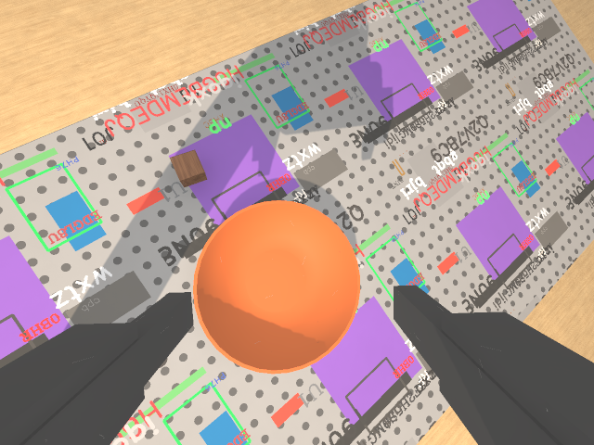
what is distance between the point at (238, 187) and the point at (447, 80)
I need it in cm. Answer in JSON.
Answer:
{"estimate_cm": 35.6}
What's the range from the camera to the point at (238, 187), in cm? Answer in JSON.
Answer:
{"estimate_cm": 29.3}
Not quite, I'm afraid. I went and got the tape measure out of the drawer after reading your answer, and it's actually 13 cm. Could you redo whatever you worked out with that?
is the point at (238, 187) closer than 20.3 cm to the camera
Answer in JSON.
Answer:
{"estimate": true}
